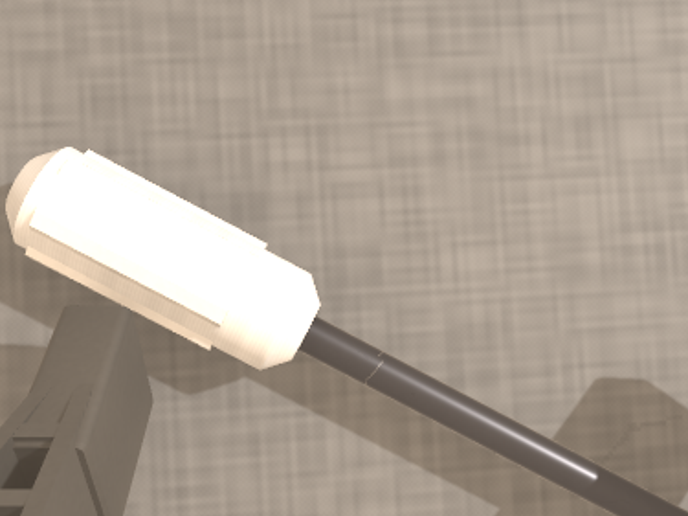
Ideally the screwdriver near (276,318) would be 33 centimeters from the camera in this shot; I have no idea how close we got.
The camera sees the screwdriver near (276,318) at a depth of 12 centimeters.
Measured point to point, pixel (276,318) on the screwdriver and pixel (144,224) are 2 centimeters apart.
